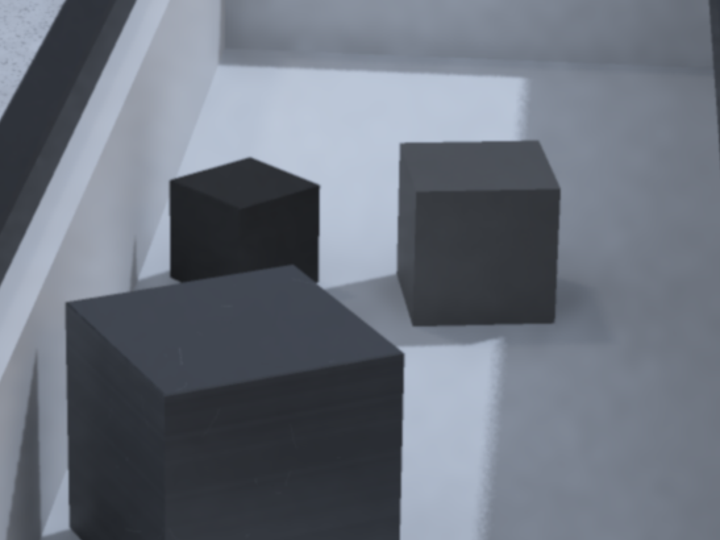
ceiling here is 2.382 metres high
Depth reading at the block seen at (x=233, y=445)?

About 0.606 metres from the camera.

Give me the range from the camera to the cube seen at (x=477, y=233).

It's roughly 0.748 metres from the lens.

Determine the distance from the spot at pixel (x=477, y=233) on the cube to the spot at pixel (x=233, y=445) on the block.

Around 0.156 metres.

